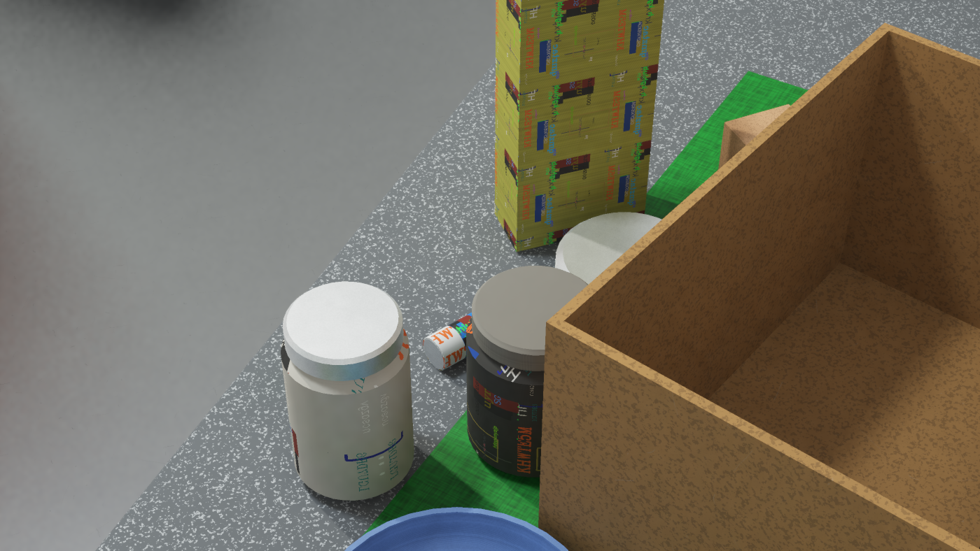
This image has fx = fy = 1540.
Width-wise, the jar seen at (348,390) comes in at 6.2 centimeters.
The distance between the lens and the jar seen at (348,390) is 74 centimeters.
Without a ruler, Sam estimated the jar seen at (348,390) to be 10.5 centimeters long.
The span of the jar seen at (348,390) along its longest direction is 11.5 centimeters.
